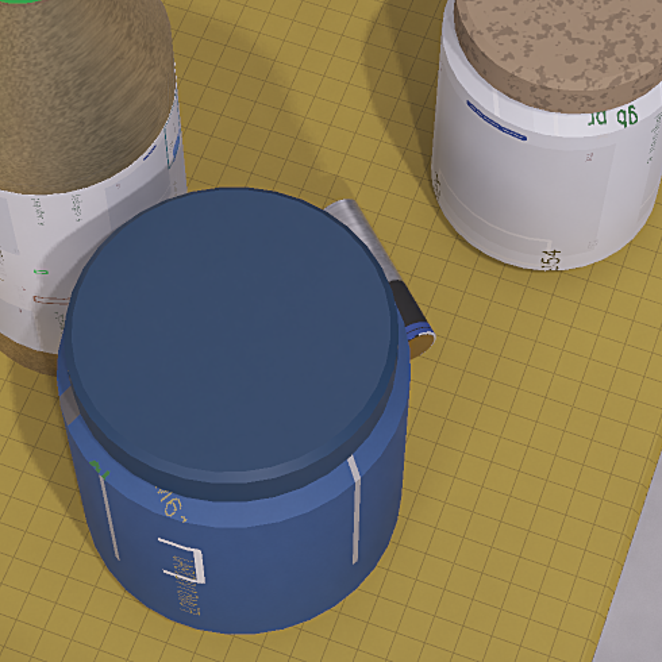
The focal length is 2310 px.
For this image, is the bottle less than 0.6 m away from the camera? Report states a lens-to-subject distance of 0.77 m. no
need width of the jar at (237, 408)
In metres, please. 0.118 m
